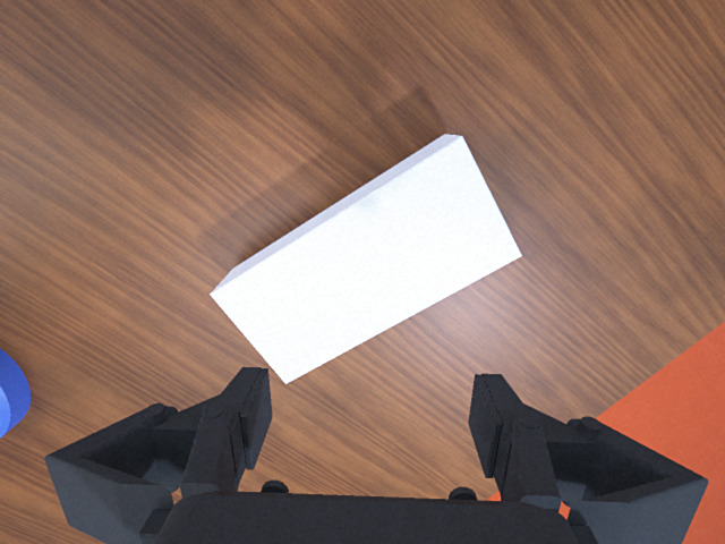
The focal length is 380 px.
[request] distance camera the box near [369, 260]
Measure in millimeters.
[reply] The box near [369, 260] sits about 195 mm away.
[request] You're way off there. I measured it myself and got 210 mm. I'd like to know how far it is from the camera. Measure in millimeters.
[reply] It's 210 mm, as stated.
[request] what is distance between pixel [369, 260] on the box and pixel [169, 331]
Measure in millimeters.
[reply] I get 166 mm.
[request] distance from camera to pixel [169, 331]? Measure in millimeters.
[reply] The camera is 276 mm from pixel [169, 331].
